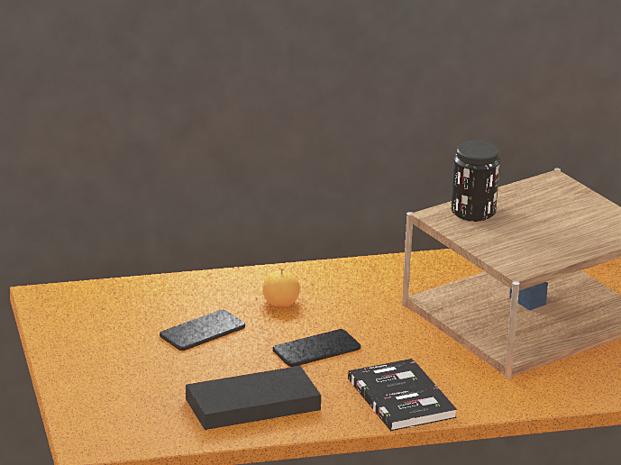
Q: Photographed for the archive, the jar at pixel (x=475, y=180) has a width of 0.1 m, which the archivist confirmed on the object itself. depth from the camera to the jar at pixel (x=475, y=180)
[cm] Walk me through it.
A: Actual size = 10.0 cm (given)
Opposite edges: (452, 179), (497, 182)
Apparent size = √((497 − 452)² + (182 − 179)²) = 45 px
Focal length ≈ 2450 px
Distance = focal length × actual size / apparent size = 2450 × 10.0 / 45 = 544.4 cm
